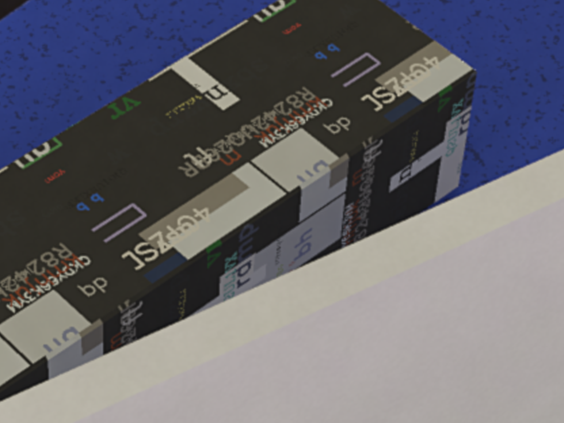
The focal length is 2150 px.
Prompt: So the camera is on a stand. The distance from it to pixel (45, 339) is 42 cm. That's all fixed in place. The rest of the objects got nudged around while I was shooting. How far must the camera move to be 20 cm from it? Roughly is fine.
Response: That would be 22 cm.

